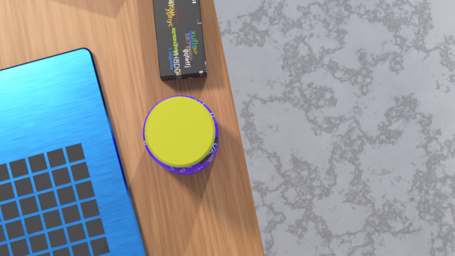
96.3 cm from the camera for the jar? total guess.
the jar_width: 6.9 cm
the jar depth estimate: 109.9 cm
